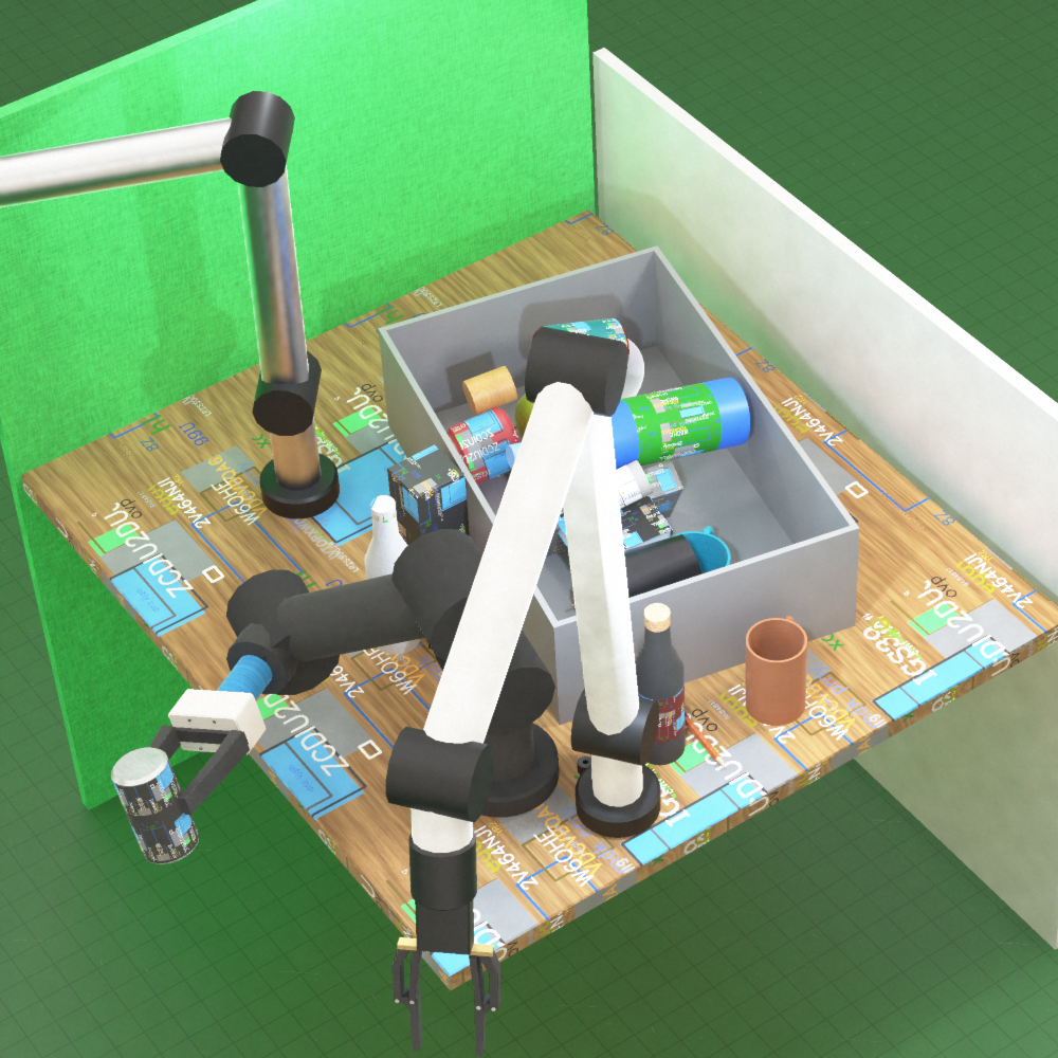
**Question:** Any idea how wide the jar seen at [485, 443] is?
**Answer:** Approx. 0.08 meters

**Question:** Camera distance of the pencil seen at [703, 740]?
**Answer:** Approx. 3.65 meters

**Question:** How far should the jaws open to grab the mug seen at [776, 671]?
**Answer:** Approx. 0.07 meters

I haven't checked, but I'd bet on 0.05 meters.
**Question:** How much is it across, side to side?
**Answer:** Approx. 0.07 meters

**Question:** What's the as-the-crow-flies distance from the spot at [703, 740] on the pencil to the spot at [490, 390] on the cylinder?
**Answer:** Approx. 0.59 meters

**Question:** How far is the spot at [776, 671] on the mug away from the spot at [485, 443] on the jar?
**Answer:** Approx. 0.55 meters

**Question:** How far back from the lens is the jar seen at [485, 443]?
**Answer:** Approx. 3.92 meters

